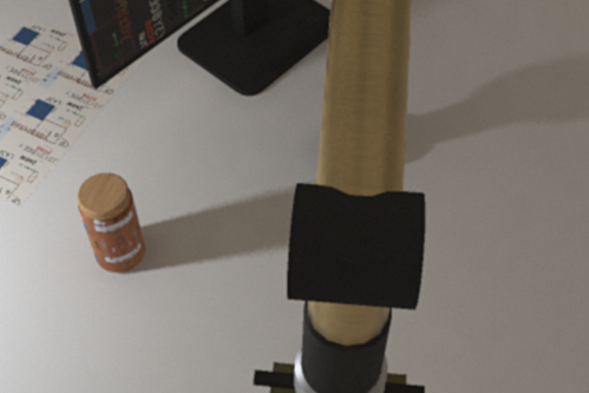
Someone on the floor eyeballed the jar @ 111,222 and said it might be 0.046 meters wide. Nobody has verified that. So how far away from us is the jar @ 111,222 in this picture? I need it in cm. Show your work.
Physical size: about 6.0 cm
Edge pixels: (87, 230), (136, 214)
Size in the image = sqrt((136 - 87)^2 + (230 - 214)^2) = 52 px
Focal length: about 910 px
Depth = focal length * physical size / size in the image = 910 * 6.0 / 52 = 105.0 cm
